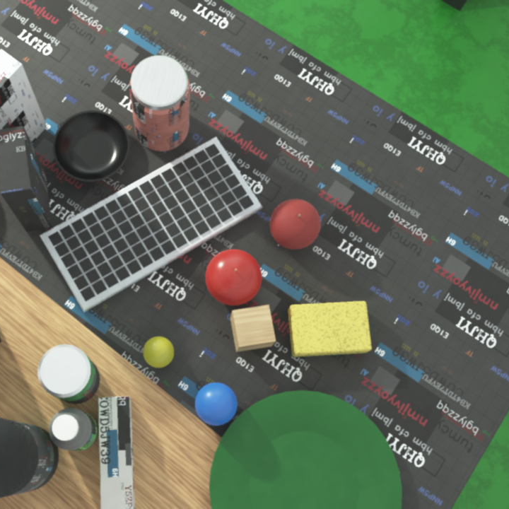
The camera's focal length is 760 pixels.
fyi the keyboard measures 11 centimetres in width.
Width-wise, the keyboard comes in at 11 centimetres.
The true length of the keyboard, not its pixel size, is 26 centimetres.
